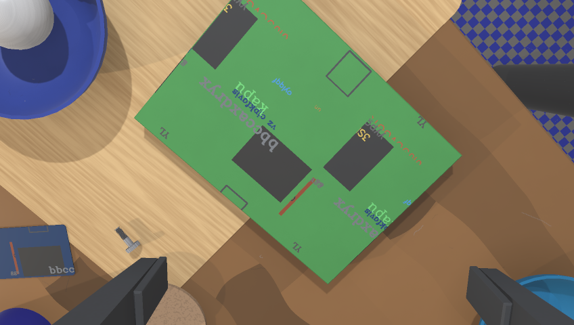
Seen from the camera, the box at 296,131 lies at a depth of 35.4 centimetres.
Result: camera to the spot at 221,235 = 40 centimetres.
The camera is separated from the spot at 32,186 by 39.5 centimetres.
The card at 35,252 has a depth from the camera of 40.9 centimetres.
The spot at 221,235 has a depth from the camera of 40 centimetres.
